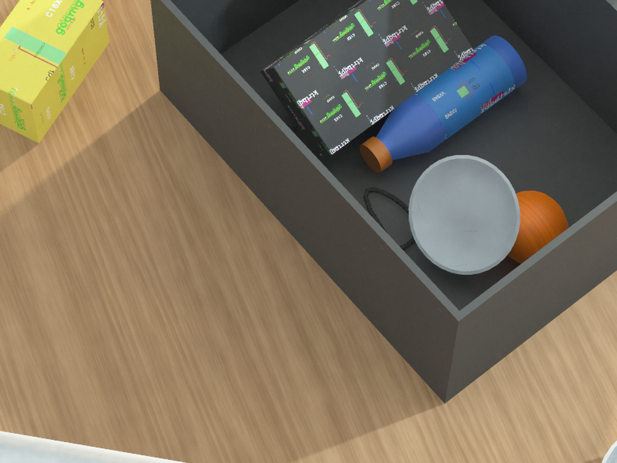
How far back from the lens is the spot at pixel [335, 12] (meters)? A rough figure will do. The depth of the spot at pixel [335, 12] is 2m.
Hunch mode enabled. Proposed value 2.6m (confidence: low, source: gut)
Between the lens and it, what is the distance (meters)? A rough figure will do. The camera sees the spot at pixel [335, 12] at a depth of 2m.
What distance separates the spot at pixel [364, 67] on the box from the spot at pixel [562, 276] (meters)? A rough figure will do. Measured point to point, the spot at pixel [364, 67] on the box and the spot at pixel [562, 276] are 0.3m apart.
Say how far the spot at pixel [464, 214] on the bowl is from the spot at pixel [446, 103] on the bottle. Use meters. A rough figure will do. Between the spot at pixel [464, 214] on the bowl and the spot at pixel [446, 103] on the bottle, the distance is 0.1m.
